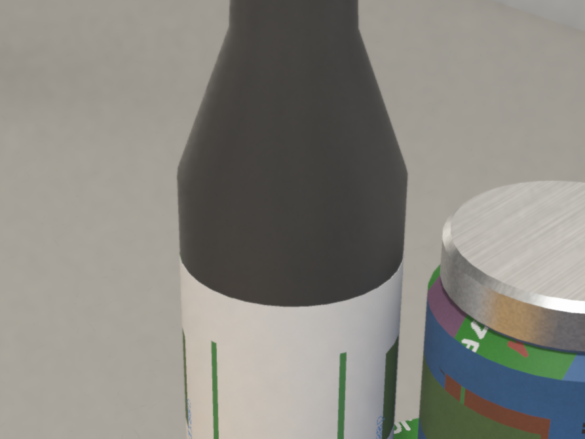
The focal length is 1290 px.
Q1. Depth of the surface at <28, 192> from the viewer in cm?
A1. about 251.3 cm

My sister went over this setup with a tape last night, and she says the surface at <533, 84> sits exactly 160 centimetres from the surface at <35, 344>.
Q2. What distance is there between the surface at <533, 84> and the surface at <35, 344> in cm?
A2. 160 cm

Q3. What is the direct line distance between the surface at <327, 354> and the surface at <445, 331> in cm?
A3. about 3.6 cm

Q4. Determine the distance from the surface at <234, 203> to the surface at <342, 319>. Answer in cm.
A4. about 4.5 cm

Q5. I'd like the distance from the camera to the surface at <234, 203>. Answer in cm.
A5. about 33.8 cm

